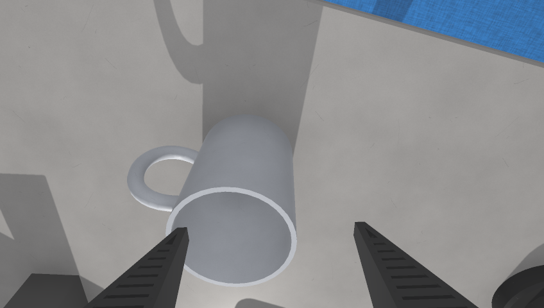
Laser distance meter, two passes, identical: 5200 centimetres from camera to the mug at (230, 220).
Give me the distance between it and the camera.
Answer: About 26.3 centimetres, going by the photo. Is 5200 centimetres a typo?
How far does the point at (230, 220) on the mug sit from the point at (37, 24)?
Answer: 19.4 centimetres
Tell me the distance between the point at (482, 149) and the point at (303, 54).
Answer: 16.4 centimetres
